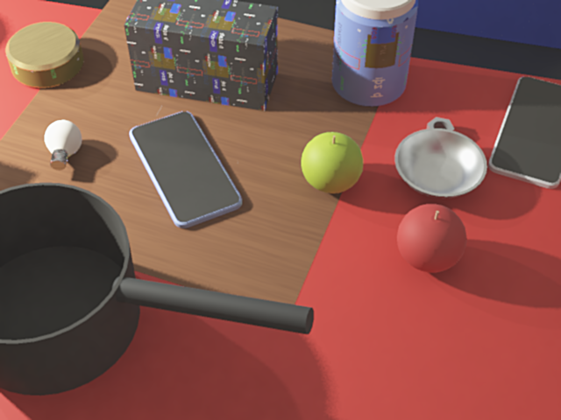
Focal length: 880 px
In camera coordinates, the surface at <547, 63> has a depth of 215.5 cm.
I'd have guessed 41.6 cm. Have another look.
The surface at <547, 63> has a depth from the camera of 215.5 cm.
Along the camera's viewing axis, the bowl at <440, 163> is 94.3 cm out.
